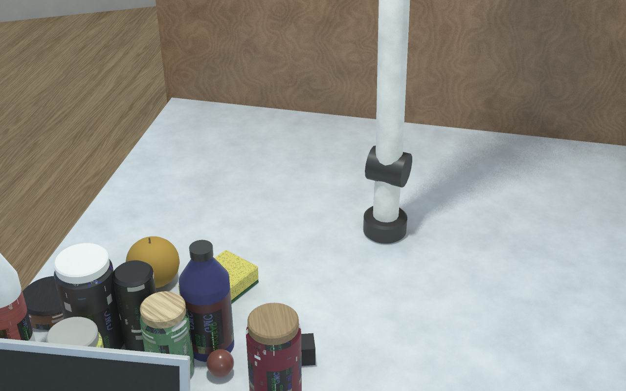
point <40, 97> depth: 3347 mm
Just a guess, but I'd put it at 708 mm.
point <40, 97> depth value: 3347 mm
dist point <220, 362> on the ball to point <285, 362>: 123 mm
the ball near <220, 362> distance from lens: 1068 mm
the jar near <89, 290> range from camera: 1037 mm
